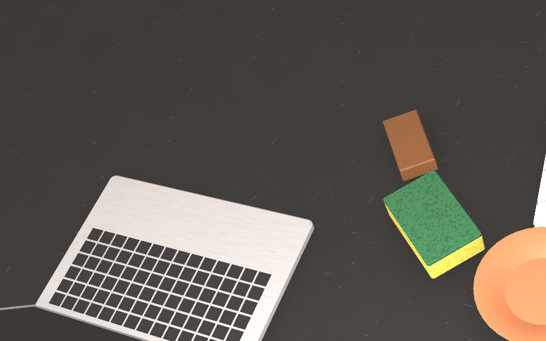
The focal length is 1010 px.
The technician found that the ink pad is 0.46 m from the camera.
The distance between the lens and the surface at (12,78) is 1.54 m.
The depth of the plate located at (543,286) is 1.07 m.
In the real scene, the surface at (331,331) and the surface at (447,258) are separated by 0.15 m, point to point.
